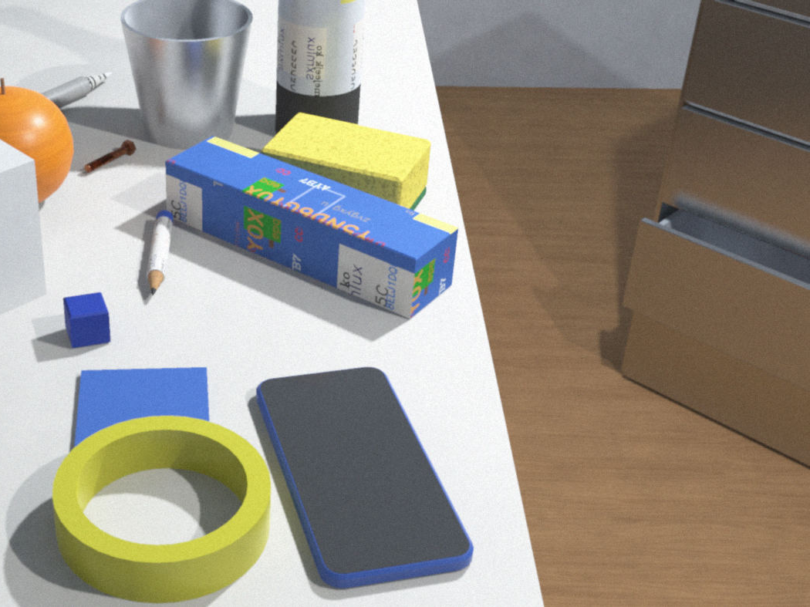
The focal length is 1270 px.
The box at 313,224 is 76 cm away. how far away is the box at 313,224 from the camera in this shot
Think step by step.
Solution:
Depth ≈ 76.0 cm (as stated)
No estimate is needed, so the answer is 76.0 cm.
